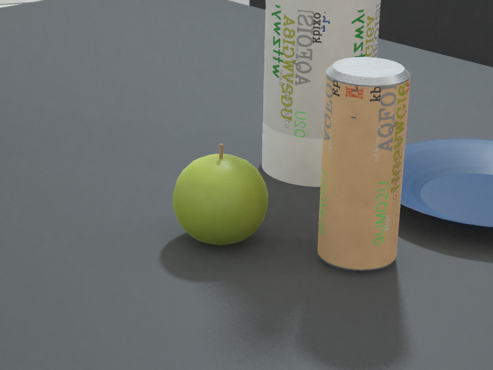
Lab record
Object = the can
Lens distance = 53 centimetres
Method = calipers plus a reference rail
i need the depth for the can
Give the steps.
Depth = 53.0 cm (given)
No estimate is needed, so the answer is 53.0 cm.
